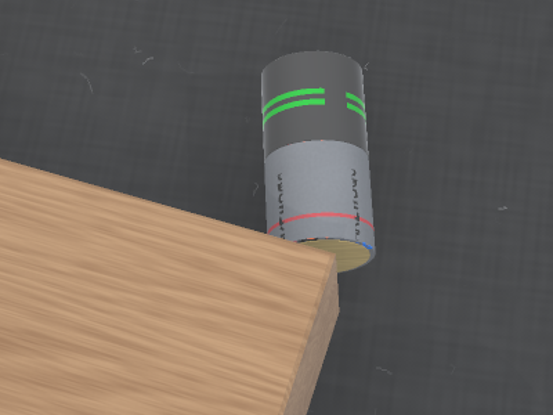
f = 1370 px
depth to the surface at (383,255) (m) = 0.344
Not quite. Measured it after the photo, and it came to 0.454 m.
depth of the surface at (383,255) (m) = 0.454
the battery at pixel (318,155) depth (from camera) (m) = 0.431
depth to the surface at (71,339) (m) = 0.39
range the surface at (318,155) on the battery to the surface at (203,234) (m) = 0.053
